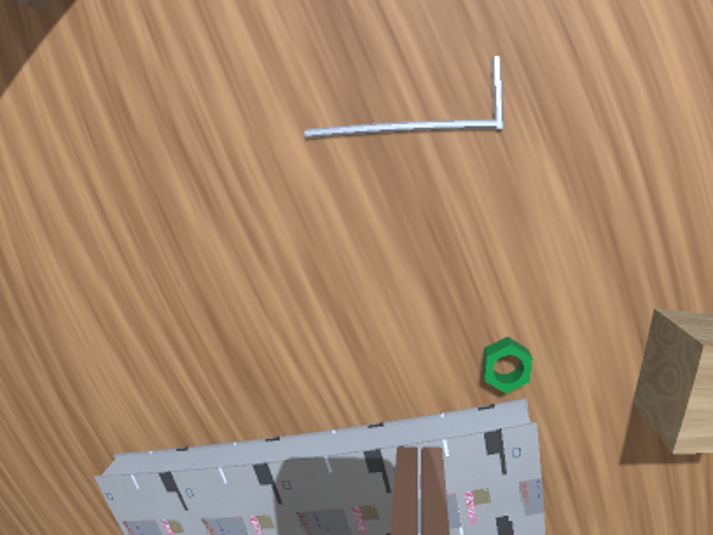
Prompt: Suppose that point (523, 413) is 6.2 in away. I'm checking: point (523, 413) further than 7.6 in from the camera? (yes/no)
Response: no

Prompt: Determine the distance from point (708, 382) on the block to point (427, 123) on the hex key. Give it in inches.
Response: I get 4.4 in.

